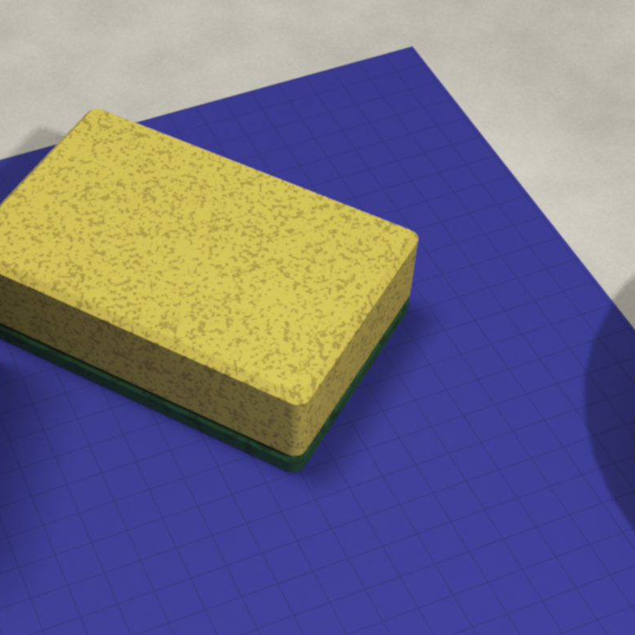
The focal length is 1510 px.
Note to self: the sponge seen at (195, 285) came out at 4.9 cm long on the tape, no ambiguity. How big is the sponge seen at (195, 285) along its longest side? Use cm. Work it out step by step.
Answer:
Real size ~ 4.9 cm (from the question)
So the length is 4.9 cm.
